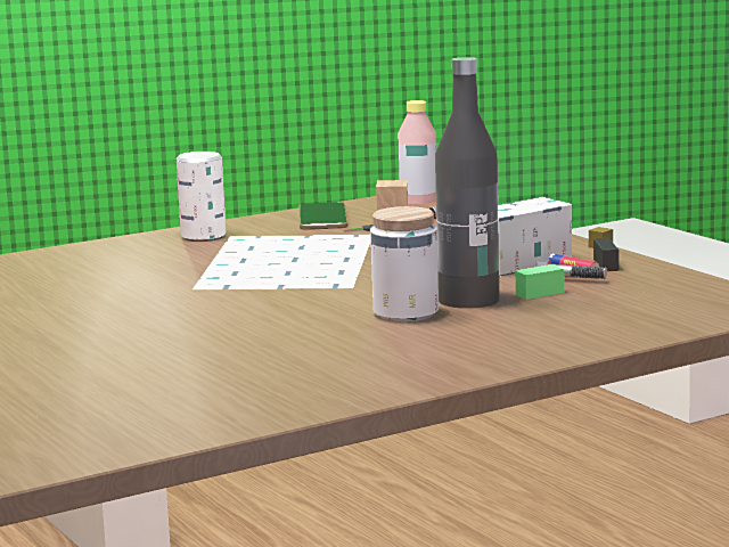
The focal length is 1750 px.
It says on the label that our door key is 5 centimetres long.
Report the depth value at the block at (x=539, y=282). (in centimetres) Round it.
~218 centimetres

